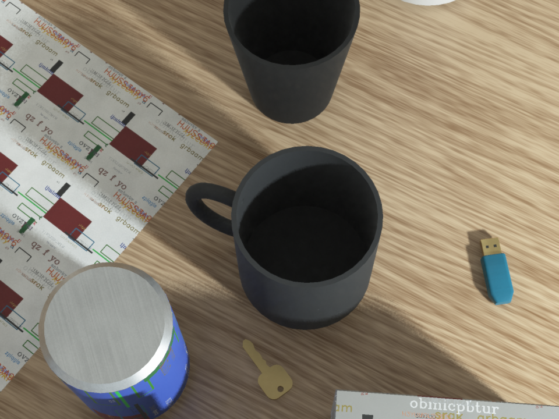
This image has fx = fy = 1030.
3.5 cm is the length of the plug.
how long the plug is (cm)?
It's 3.5cm long.
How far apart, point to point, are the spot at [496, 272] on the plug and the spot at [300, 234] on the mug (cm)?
I get 10.2cm.
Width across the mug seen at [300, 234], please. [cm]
7.6cm wide.
